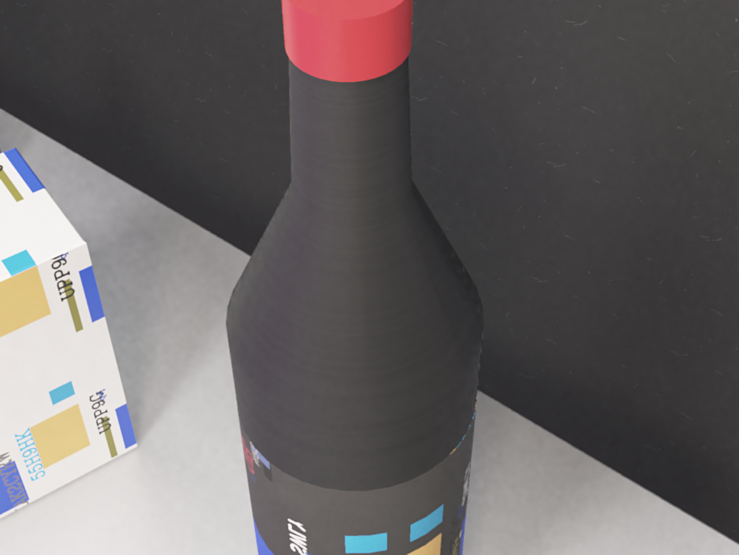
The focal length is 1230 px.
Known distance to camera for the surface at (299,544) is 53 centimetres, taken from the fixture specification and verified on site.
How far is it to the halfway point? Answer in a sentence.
Going by the figure you gave, it's 26.5 centimetres.

